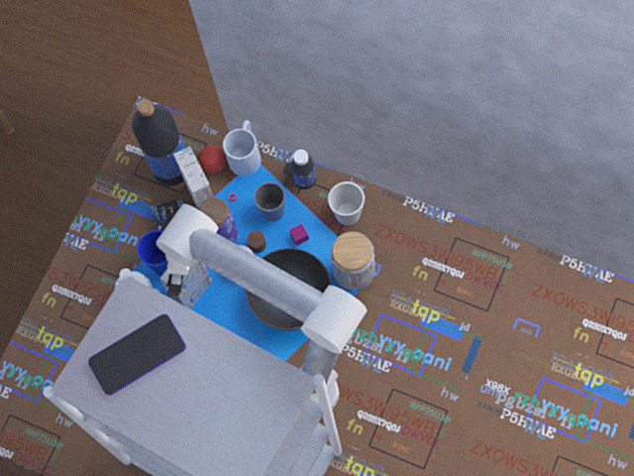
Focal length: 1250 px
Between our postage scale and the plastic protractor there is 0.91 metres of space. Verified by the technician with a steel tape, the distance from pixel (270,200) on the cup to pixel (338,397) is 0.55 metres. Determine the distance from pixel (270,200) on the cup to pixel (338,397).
0.55 metres.
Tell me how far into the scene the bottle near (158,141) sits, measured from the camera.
Around 3.06 metres.
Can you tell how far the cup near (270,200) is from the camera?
Around 3.27 metres.
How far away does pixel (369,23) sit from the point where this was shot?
Around 3.23 metres.
